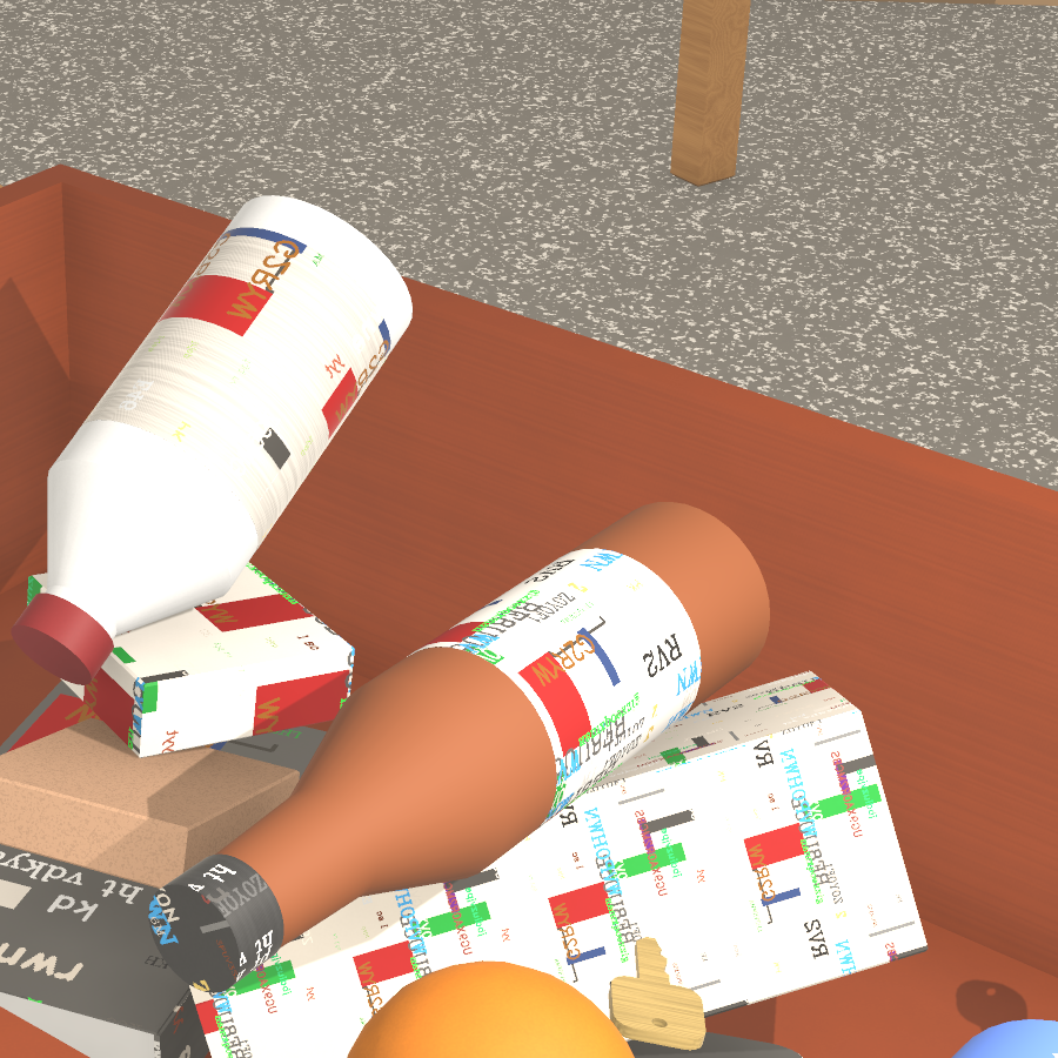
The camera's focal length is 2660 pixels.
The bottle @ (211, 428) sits 83.7 cm from the camera.
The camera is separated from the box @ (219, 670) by 84 cm.
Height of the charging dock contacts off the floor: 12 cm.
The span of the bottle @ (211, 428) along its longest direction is 17.6 cm.
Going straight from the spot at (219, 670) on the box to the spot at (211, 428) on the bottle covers 7.6 cm.
